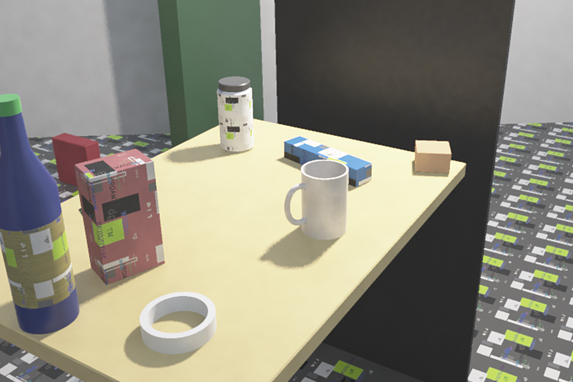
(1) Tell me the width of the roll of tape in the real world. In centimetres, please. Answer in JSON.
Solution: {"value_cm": 9.1}
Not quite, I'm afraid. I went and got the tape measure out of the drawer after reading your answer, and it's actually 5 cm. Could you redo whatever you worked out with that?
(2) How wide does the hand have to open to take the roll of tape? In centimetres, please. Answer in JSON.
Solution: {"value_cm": 5}
